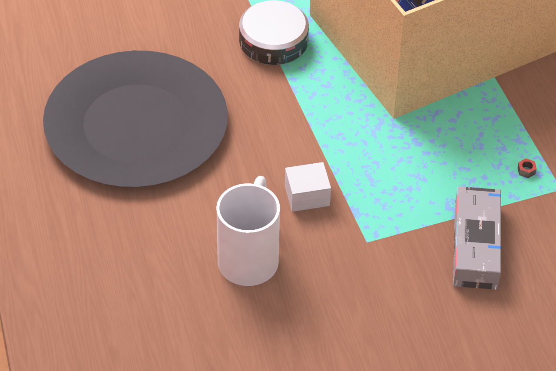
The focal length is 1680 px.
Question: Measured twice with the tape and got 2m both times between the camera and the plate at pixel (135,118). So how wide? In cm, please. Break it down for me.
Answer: Depth ≈ 200.0 cm, as given
Edge pixels: (43, 118), (227, 118)
Size in pixels = 227 − 43 = 184 px
Physical size = depth × size in pixels ÷ focal length = 200.0 × 184 ÷ 1680 = 21.9 cm
